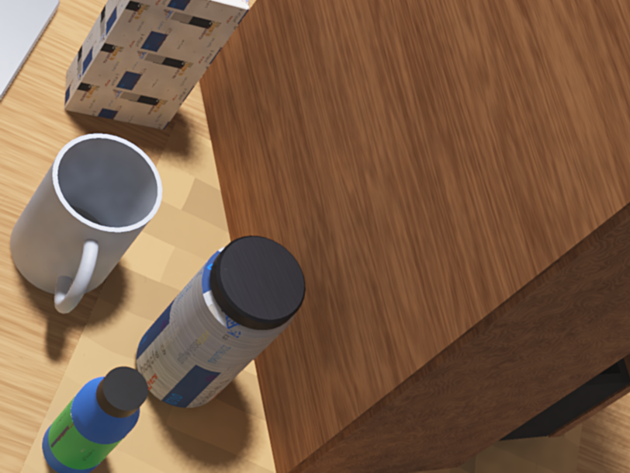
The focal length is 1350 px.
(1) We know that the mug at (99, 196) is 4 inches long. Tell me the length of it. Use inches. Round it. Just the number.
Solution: 4
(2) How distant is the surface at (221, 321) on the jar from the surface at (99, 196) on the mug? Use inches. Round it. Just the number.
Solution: 6
